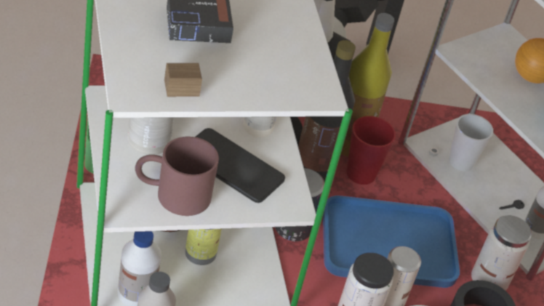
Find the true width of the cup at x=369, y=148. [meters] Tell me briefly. Something like 0.07 metres.
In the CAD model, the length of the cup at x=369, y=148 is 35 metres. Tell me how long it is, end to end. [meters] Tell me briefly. 35 metres can't be right. It looks like about 0.12 metres.
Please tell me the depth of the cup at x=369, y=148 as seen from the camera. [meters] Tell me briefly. I'd say 2.03 metres.
